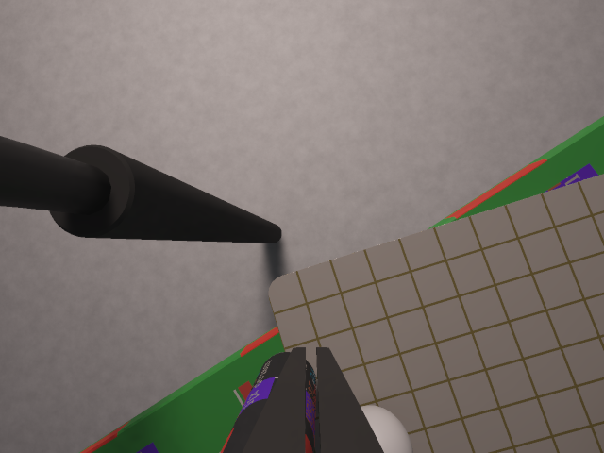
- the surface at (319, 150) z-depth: 123 centimeters
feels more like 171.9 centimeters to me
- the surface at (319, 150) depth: 123 centimeters
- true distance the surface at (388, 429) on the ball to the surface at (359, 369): 5.1 centimeters
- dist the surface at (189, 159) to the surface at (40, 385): 125.1 centimeters
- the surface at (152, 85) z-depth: 131 centimeters
